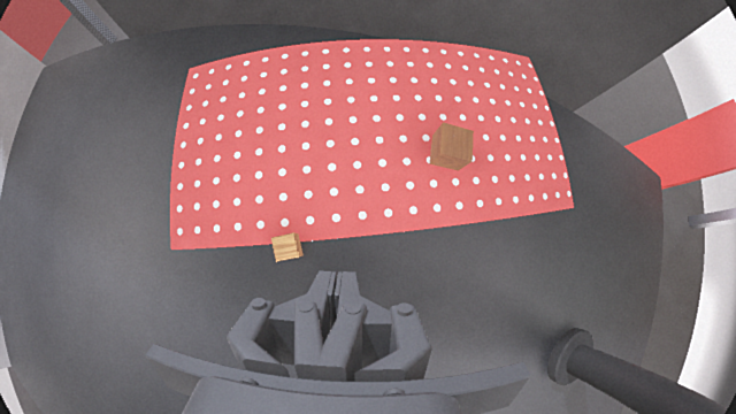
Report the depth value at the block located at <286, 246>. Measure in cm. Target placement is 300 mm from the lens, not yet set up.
23.1 cm.
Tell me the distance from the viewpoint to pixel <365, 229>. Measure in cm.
26.2 cm.
